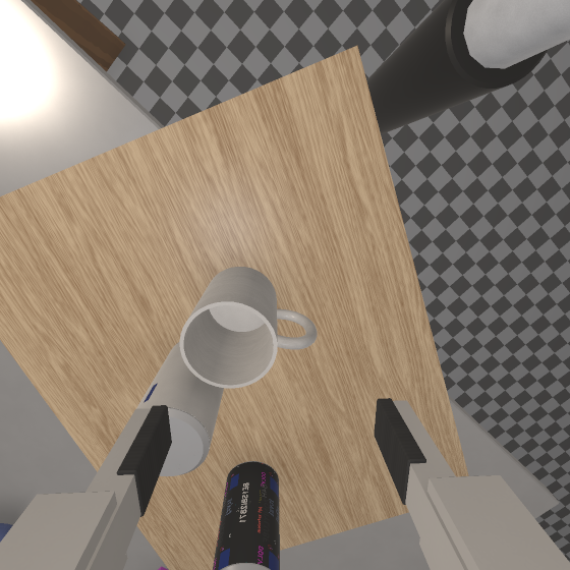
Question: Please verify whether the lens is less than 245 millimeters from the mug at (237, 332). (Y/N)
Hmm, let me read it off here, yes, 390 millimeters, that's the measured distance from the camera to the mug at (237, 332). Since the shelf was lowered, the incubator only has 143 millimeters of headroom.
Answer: N

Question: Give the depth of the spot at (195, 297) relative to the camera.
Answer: 381 millimeters

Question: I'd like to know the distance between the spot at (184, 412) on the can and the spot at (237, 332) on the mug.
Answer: 129 millimeters

